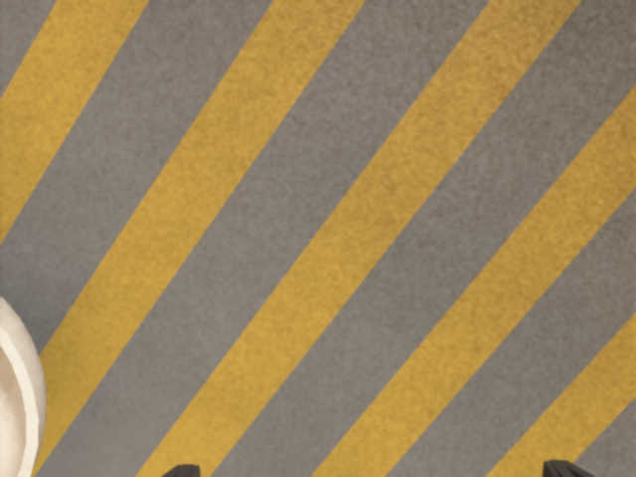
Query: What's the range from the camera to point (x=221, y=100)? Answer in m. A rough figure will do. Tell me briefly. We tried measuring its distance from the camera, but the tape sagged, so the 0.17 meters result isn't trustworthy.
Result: Maybe 0.14 meters.
